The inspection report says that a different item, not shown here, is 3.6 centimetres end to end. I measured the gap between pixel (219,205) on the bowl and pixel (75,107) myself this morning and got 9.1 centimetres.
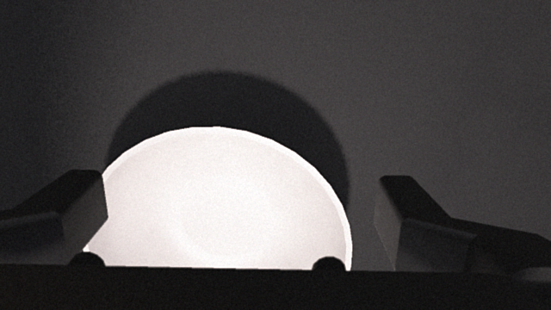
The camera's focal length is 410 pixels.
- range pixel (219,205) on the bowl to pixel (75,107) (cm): 9.1
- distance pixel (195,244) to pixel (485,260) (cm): 19.3
